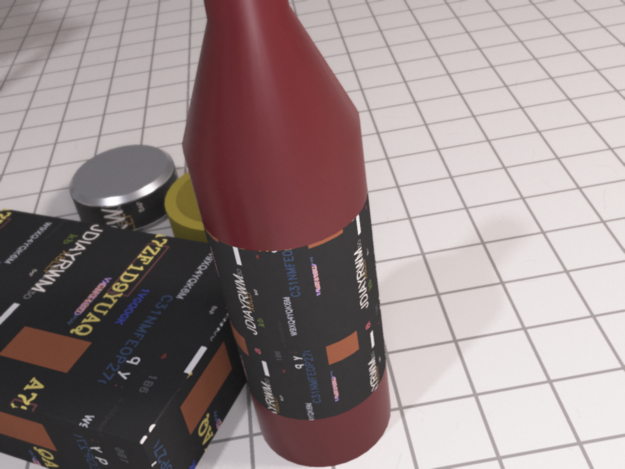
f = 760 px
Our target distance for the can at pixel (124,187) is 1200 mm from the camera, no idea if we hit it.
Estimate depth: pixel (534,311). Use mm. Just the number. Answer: 473
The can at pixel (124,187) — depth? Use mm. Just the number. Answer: 585
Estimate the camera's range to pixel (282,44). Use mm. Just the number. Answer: 281
